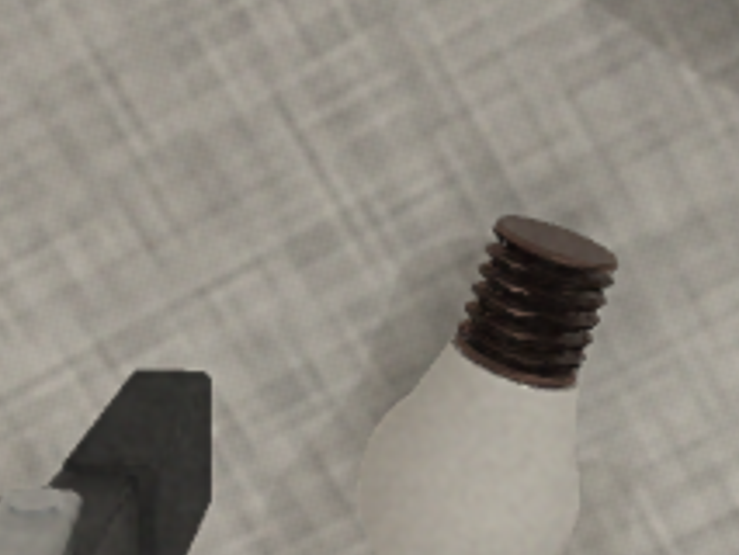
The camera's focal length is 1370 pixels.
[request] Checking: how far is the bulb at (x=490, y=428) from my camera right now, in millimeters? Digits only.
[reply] 168
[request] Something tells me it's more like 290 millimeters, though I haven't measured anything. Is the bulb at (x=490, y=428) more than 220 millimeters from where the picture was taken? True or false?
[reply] false
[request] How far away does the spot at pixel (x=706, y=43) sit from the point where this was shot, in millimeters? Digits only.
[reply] 178
